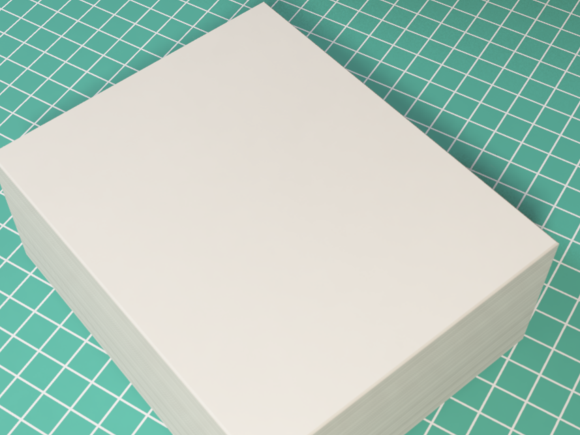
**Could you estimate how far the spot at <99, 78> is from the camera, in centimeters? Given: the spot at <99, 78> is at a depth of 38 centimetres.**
38 centimetres

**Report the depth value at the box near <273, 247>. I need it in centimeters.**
approx. 26.9 centimetres

